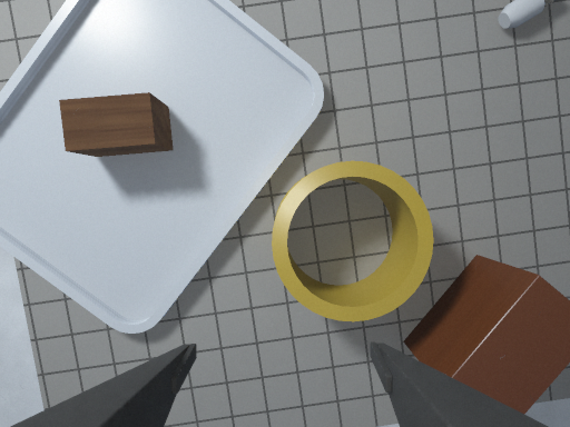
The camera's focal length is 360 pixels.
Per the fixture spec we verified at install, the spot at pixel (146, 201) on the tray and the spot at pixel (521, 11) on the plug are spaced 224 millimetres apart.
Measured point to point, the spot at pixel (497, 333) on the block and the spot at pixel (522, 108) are 127 millimetres apart.
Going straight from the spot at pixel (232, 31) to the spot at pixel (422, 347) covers 198 millimetres.
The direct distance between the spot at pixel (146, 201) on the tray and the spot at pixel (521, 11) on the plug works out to 224 millimetres.
